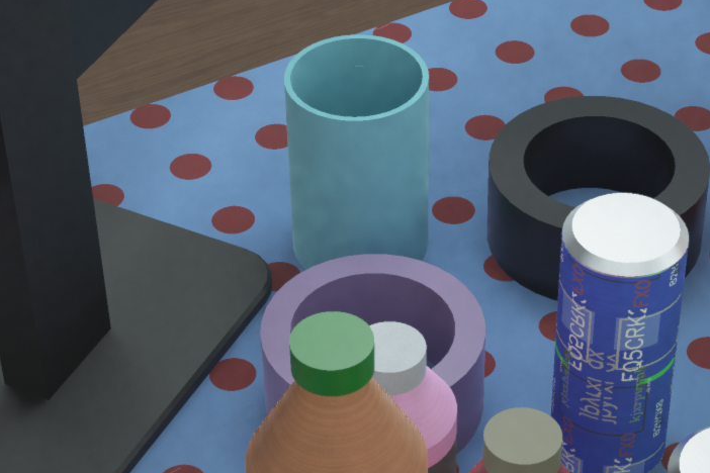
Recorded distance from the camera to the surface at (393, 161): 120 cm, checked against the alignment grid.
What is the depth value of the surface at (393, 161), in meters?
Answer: 1.2
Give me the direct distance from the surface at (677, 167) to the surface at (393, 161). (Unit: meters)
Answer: 0.178
